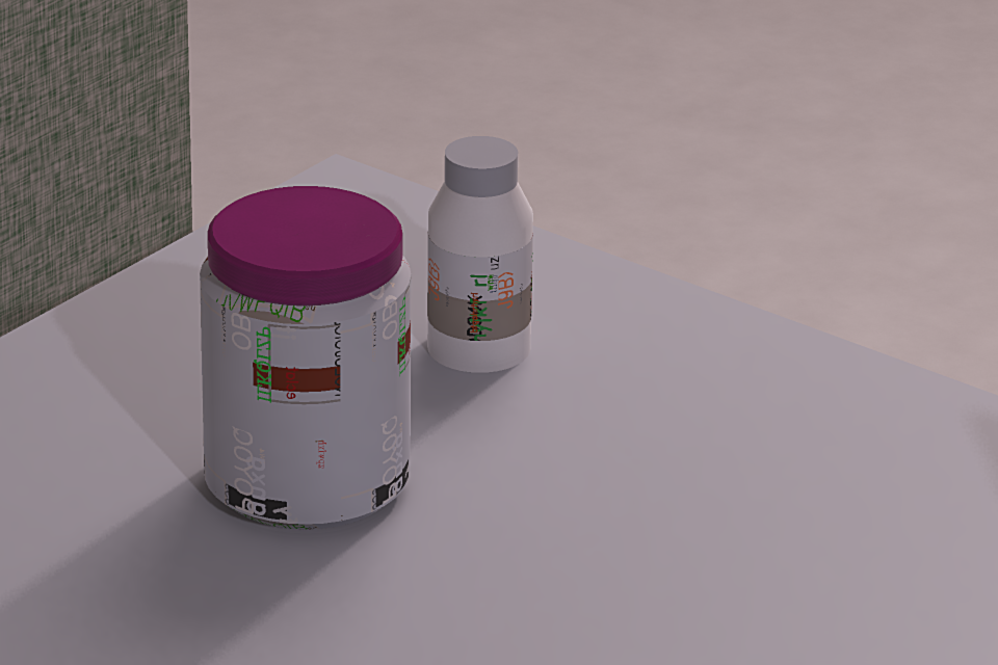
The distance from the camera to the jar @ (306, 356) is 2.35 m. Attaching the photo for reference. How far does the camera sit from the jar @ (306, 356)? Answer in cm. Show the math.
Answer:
Distance = 235.0 cm (from the question)
There's nothing to calculate: the depth is 235.0 cm.
